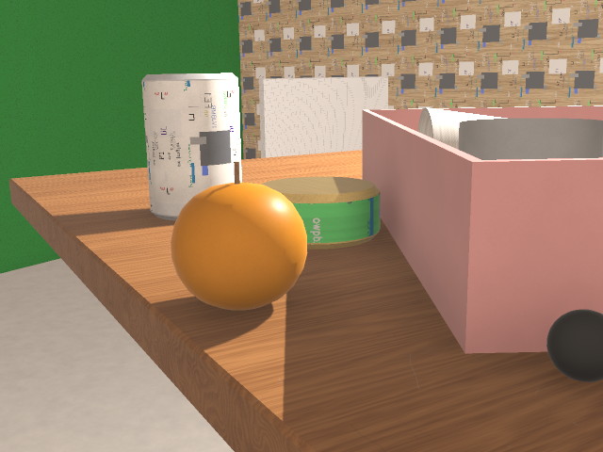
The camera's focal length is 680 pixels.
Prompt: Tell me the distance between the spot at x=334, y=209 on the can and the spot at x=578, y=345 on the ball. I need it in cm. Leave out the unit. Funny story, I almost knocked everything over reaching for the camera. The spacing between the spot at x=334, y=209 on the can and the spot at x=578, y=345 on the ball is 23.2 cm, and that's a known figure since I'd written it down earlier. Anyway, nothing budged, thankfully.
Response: 23.2

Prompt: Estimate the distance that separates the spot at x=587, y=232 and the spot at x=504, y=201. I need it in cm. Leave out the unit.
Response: 3.8

